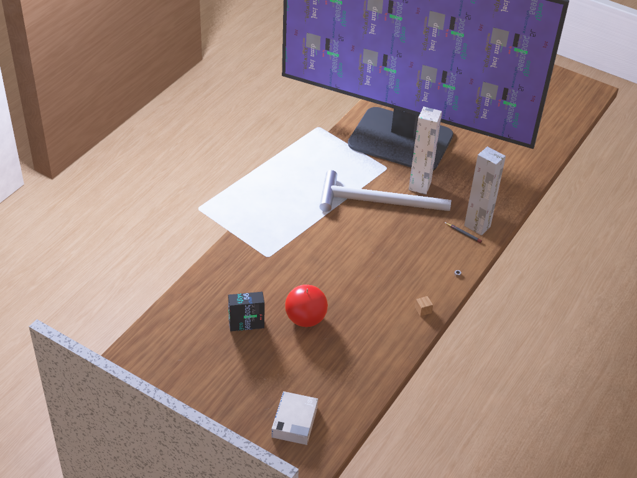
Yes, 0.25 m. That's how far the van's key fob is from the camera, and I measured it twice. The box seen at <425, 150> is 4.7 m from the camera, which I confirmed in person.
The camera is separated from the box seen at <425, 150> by 4.7 m.
